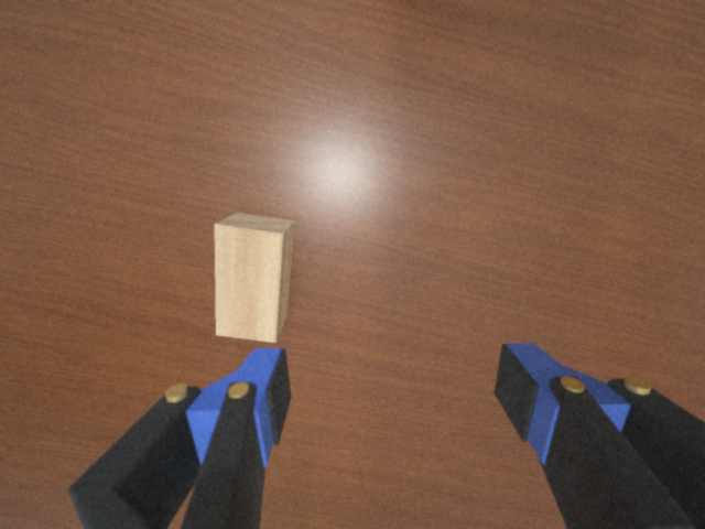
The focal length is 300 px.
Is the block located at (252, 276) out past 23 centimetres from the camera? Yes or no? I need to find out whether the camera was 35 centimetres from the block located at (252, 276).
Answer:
No
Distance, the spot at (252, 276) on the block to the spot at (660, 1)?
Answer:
21 centimetres
